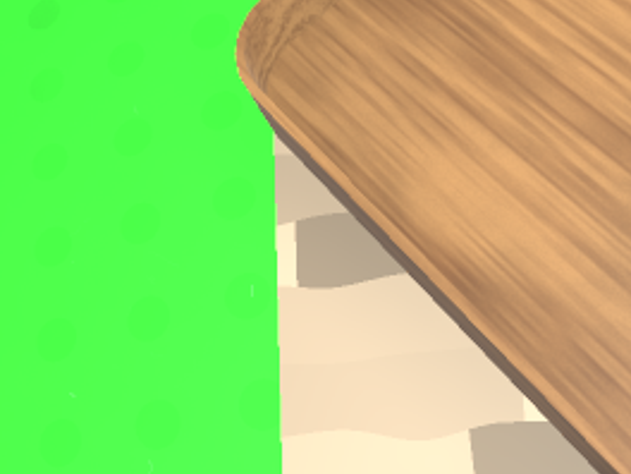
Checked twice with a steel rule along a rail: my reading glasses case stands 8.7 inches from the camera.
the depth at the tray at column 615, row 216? Estimated at 10.6 inches.
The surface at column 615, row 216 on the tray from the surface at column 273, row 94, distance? roughly 5.3 inches
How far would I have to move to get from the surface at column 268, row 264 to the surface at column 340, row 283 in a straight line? Around 1.2 inches, point to point.
